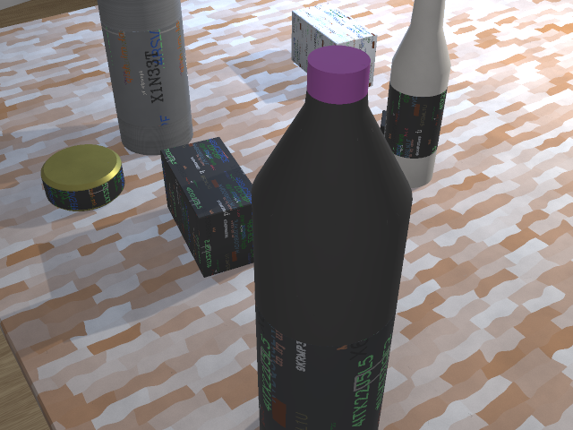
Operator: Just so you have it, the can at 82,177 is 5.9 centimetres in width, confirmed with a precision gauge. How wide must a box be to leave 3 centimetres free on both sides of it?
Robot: 11.9 centimetres
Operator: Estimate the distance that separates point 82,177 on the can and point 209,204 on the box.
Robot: 12.8 centimetres
